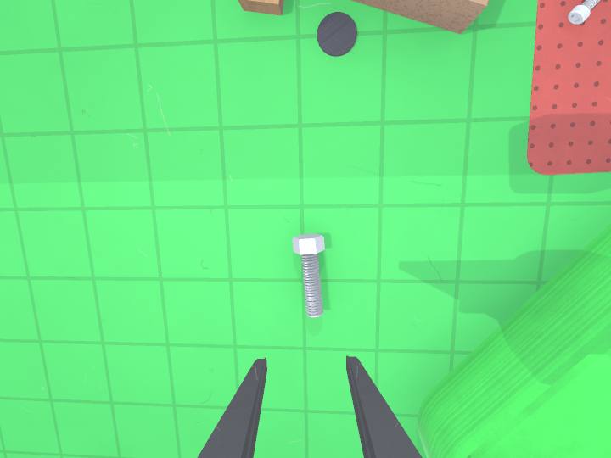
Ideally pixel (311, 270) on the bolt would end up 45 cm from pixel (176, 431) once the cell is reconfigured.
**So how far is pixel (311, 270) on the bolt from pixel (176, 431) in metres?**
My estimate is 0.186 m.

